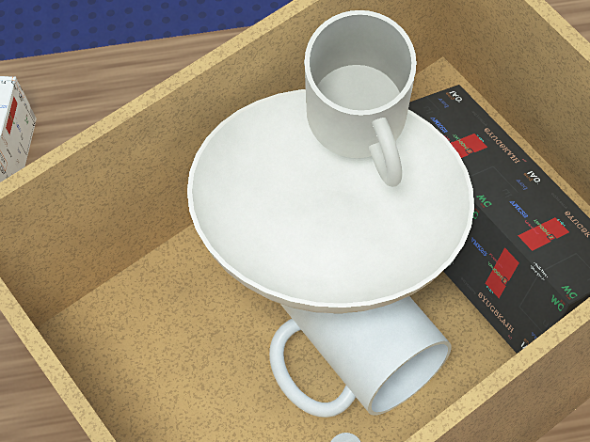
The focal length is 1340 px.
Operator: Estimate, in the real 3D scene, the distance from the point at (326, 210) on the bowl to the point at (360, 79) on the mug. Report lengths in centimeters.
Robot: 9.4 centimeters
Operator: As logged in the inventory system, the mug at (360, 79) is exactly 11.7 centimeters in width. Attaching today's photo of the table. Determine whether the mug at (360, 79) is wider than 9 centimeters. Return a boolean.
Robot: True
